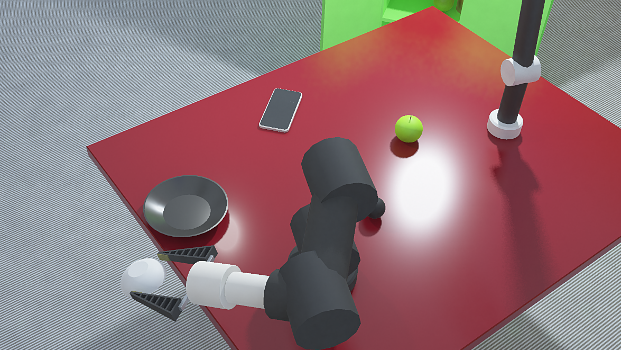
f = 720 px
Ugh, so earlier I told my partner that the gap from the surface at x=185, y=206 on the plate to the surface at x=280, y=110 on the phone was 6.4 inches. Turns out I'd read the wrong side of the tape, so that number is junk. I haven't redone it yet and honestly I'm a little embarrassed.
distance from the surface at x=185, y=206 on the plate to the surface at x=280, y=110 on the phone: 13.7 inches
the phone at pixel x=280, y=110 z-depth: 64.1 inches
